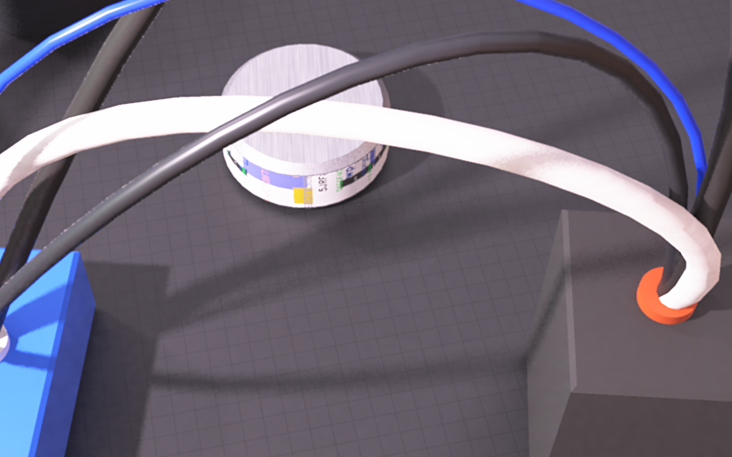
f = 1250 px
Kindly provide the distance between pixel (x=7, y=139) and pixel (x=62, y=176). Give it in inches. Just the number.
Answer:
7.7
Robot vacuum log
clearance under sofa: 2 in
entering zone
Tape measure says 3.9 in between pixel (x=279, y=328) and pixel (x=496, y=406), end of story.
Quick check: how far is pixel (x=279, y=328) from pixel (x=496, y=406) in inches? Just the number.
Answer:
3.9
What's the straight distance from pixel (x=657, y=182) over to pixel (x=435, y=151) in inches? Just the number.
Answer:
10.5
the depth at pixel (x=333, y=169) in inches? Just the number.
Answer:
21.8
